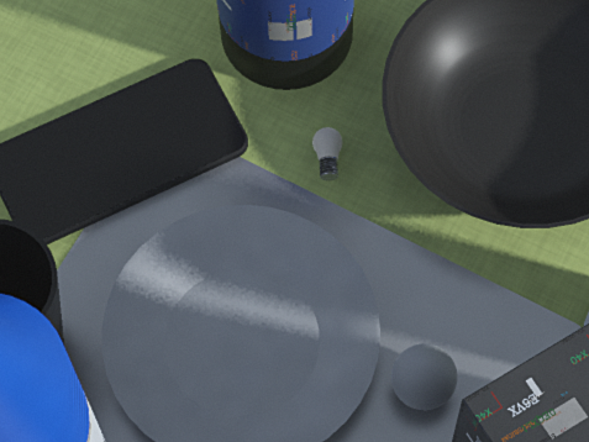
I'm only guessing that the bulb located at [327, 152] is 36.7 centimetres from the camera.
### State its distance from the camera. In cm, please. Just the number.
110

